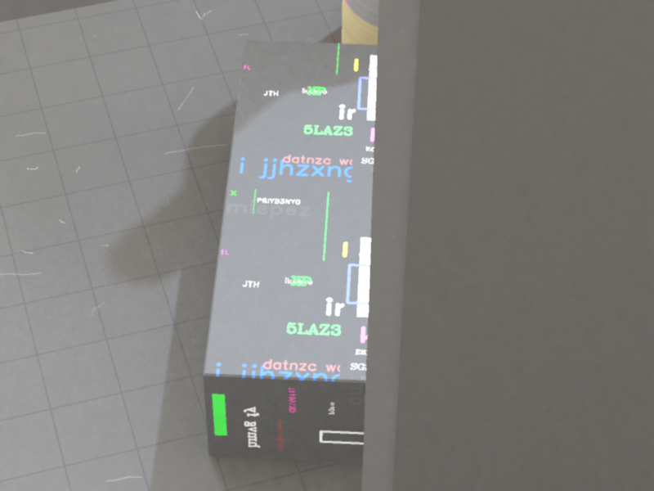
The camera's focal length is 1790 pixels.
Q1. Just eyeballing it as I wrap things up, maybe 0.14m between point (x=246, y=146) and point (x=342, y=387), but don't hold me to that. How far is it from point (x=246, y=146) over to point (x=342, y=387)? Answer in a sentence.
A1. The direct distance between point (x=246, y=146) and point (x=342, y=387) works out to 0.15m.

